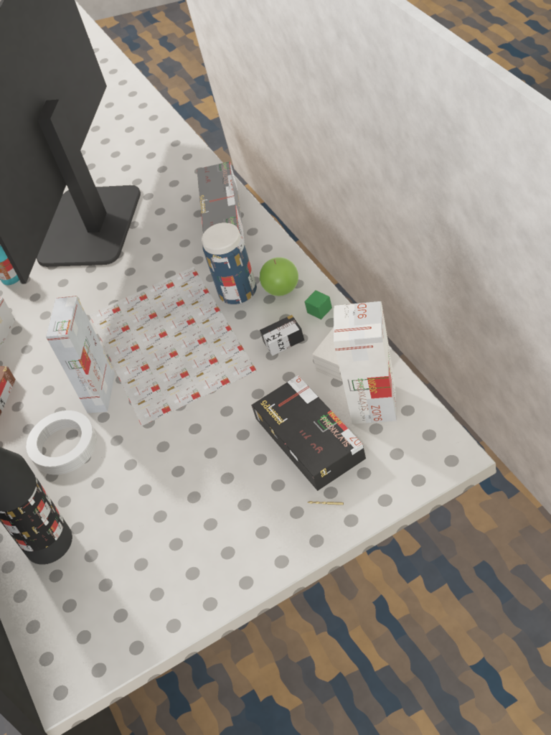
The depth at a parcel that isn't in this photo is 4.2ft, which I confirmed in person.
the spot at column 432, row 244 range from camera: 7ft
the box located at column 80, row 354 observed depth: 5ft
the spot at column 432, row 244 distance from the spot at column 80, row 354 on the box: 3ft
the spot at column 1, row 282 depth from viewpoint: 6ft
